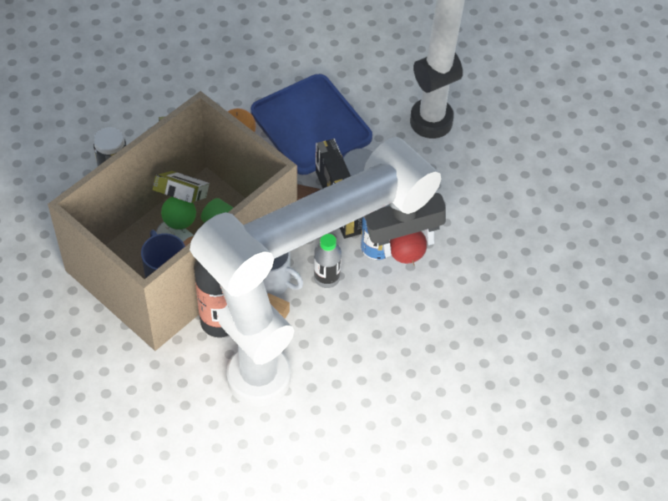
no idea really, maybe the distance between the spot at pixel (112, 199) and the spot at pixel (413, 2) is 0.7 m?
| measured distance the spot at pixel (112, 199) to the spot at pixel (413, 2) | 0.9 m. |
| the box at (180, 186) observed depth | 2.5 m. |
